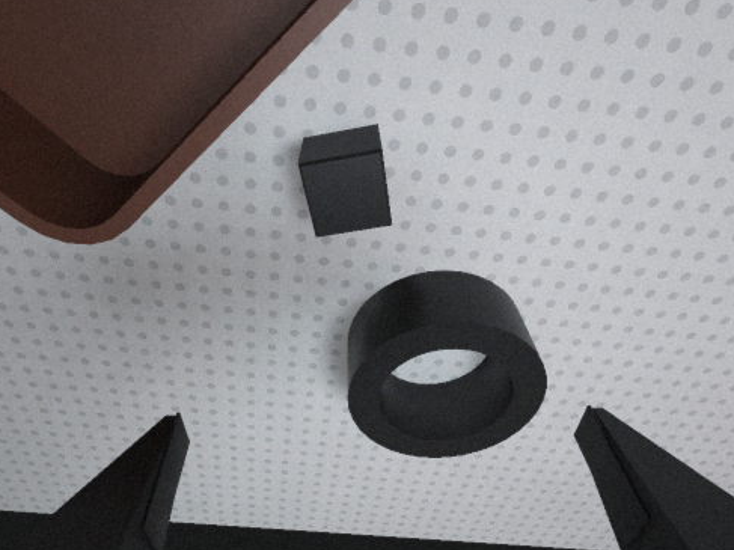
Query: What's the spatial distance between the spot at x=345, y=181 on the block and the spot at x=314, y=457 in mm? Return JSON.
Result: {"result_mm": 252}
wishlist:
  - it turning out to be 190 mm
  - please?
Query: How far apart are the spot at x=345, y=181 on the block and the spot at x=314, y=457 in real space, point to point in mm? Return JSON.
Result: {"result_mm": 252}
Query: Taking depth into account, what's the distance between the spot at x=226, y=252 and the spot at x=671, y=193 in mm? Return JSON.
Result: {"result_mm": 238}
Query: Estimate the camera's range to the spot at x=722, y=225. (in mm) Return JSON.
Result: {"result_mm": 273}
